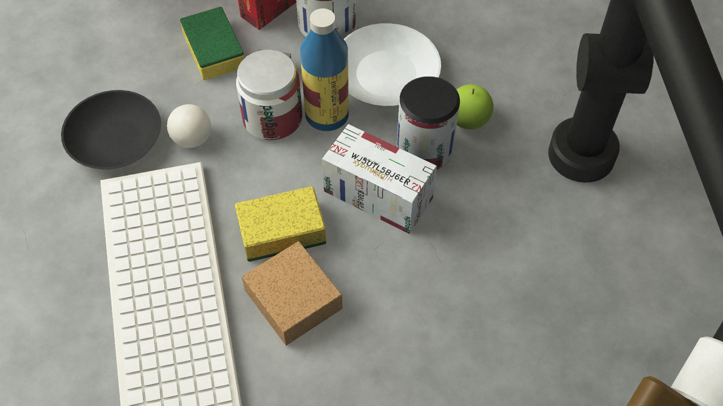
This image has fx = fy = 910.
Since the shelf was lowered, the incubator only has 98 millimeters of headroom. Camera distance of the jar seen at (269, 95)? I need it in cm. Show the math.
Actual span ~ 11.7 cm
Edges: (263, 50), (276, 139)
Apparent span = sqrt((276 - 263)**2 + (139 - 50)**2) = 90 px
Depth = focal length * actual span / apparent span = 910 * 11.7 / 90 = 118.3 cm
